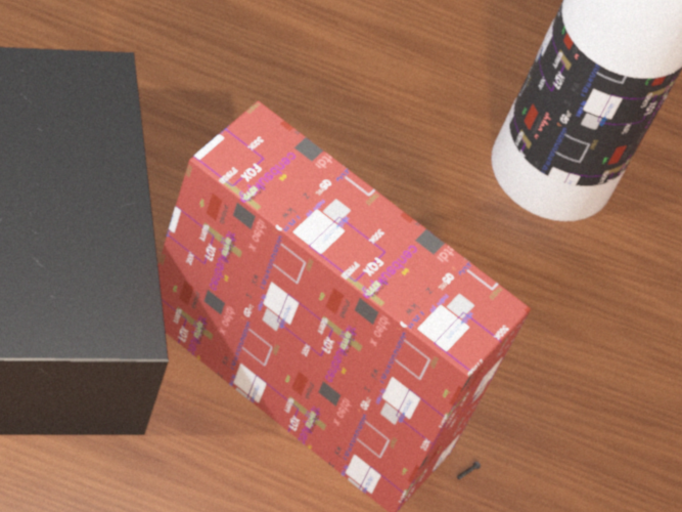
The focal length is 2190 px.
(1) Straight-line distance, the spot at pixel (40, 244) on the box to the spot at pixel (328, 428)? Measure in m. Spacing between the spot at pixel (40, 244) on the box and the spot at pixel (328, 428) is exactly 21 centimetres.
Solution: 0.21 metres.
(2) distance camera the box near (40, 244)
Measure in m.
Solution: 1.3 metres.
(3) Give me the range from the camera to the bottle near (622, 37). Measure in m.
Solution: 1.38 metres.
